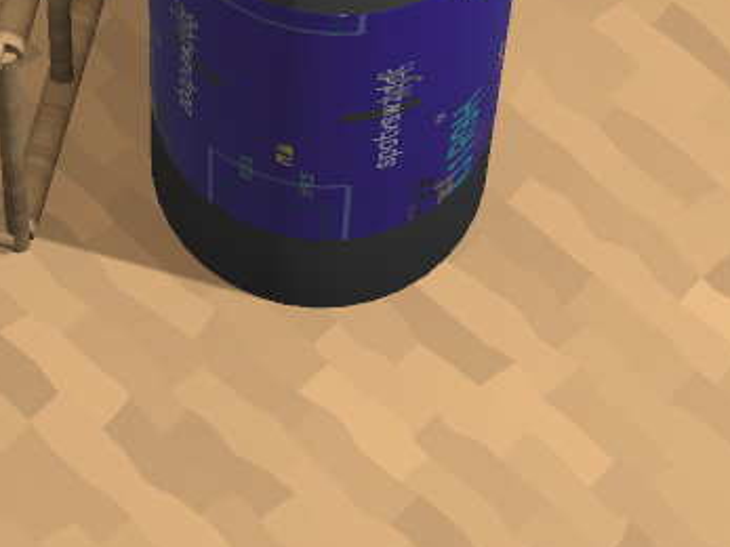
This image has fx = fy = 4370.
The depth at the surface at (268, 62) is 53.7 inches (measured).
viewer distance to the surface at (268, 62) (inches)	53.7
